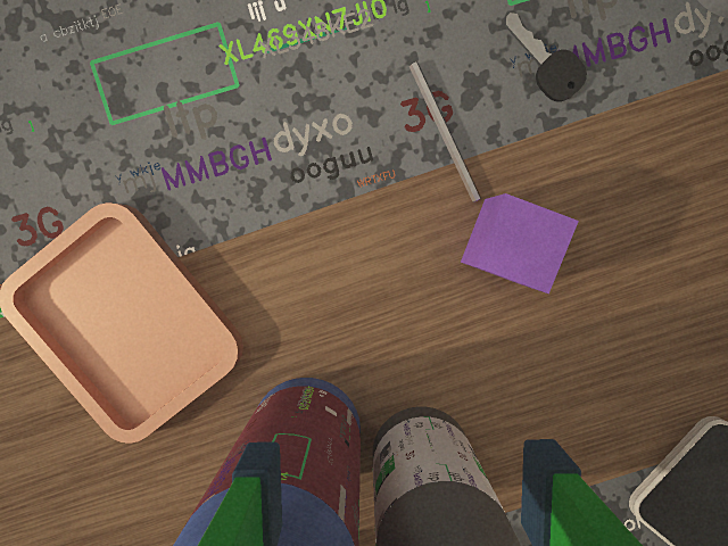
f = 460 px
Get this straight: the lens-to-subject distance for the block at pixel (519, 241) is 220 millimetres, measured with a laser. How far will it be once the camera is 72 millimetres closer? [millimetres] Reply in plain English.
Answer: Going by the figure you gave, it's 148 millimetres.
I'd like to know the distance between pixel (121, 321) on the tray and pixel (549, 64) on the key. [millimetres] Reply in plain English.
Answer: It comes to 276 millimetres.
